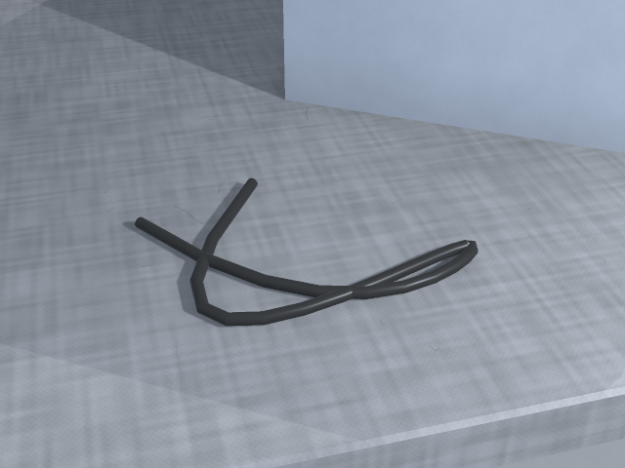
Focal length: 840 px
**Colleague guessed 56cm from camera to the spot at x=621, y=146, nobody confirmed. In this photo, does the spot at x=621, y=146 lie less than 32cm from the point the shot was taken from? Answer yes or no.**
No

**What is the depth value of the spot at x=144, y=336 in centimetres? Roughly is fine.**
Around 34cm

